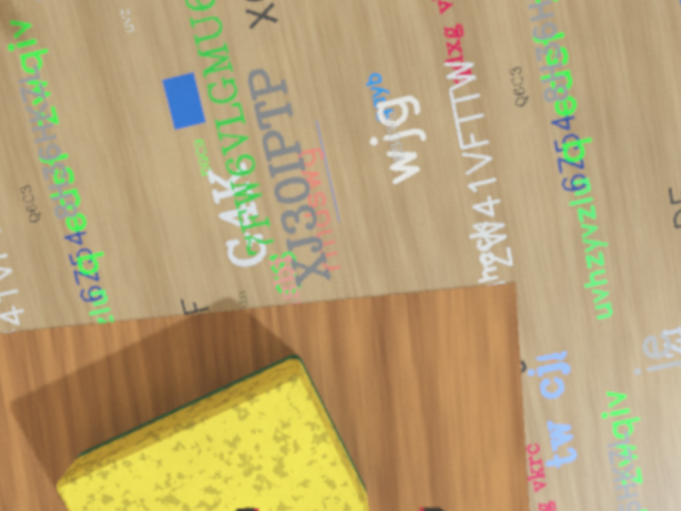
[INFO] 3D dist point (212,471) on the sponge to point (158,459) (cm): 2
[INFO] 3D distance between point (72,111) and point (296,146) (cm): 8.4
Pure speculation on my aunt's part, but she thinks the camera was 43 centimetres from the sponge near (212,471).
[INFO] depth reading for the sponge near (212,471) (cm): 28.2
